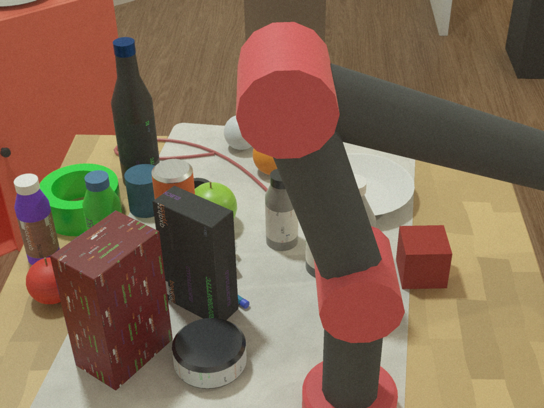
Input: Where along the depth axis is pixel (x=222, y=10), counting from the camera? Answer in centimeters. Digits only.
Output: 377.3
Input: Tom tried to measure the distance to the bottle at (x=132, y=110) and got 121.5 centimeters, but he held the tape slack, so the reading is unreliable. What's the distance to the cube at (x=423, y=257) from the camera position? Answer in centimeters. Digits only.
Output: 99.7
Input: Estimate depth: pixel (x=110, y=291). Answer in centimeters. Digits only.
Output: 82.9
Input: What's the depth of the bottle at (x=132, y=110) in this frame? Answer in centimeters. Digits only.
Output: 113.2
